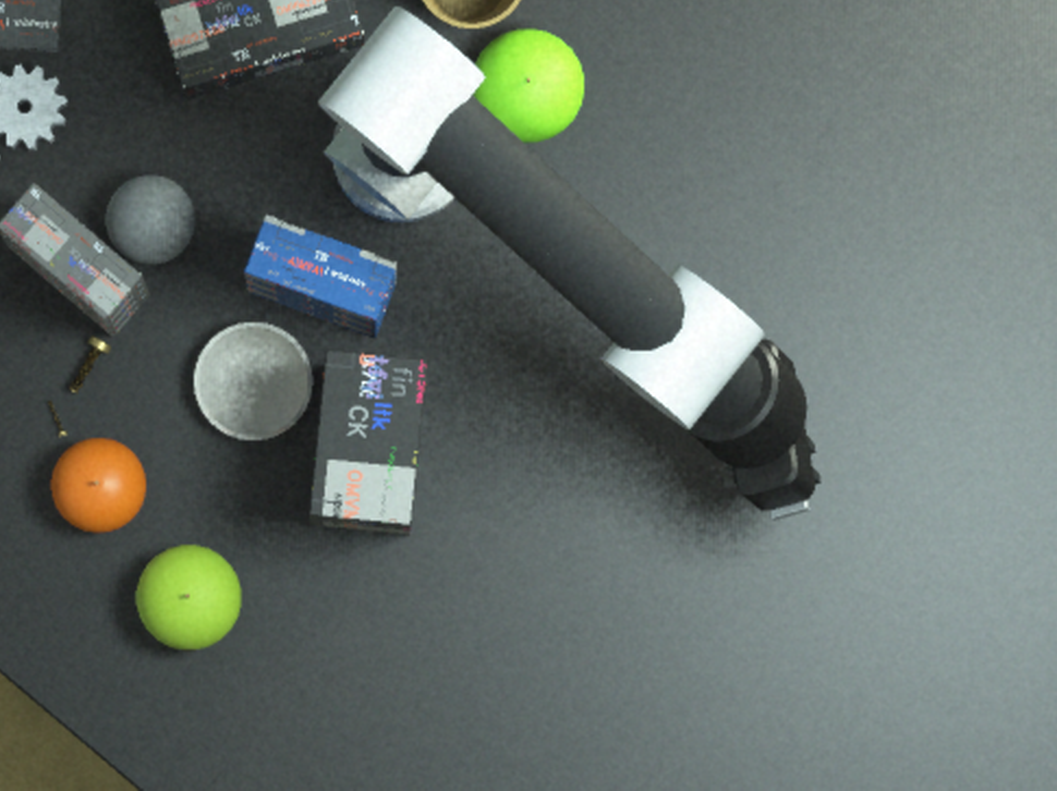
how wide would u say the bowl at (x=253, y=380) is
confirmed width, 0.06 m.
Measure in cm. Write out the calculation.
True size = 6.0 cm (as stated)
Answer: 6.0 cm
